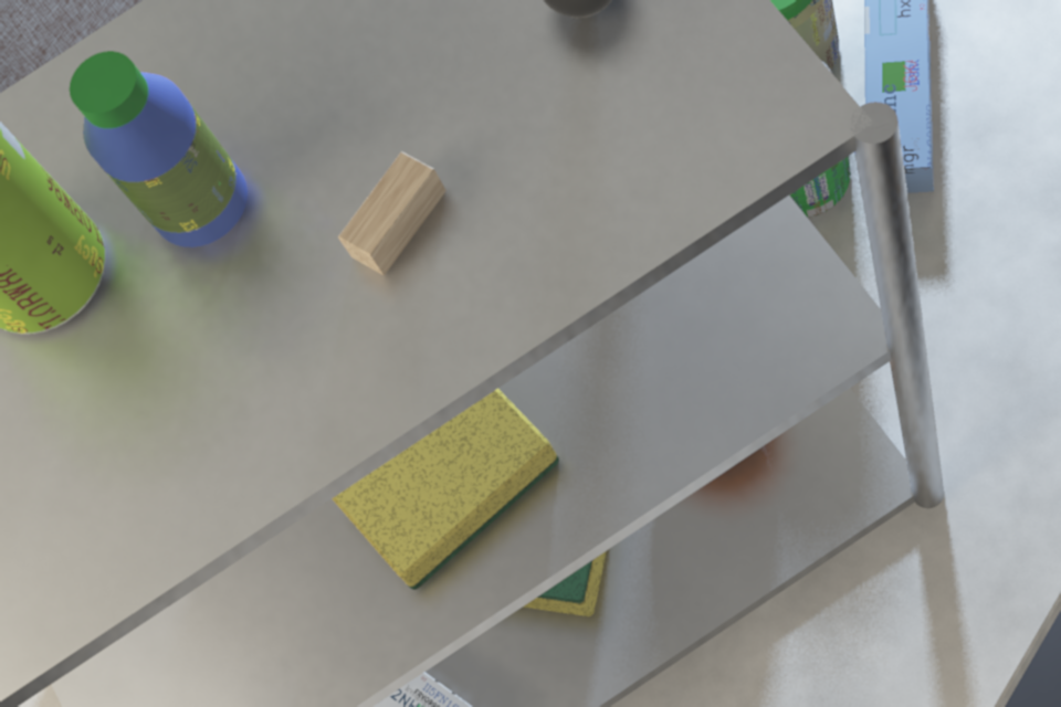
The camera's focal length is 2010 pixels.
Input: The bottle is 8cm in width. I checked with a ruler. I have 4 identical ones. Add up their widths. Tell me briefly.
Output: It works out to 32cm.
